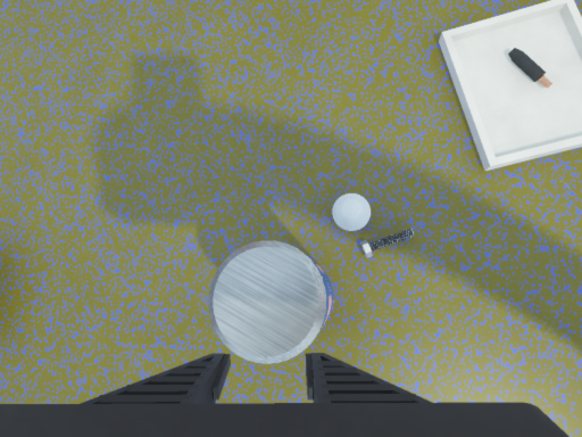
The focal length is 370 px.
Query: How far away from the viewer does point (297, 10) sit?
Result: 0.37 m
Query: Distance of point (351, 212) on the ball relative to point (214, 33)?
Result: 0.239 m
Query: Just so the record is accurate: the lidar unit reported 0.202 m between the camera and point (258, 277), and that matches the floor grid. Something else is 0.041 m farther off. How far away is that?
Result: 0.243 m
